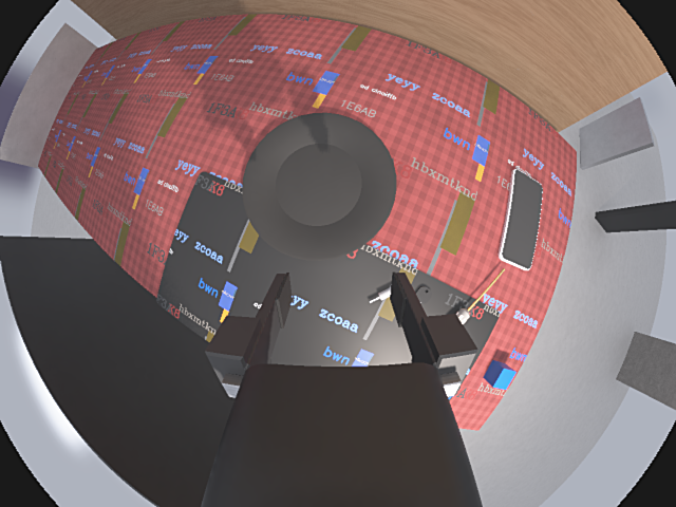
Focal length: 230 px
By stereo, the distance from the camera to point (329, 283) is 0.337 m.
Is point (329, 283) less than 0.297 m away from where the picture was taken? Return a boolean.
false
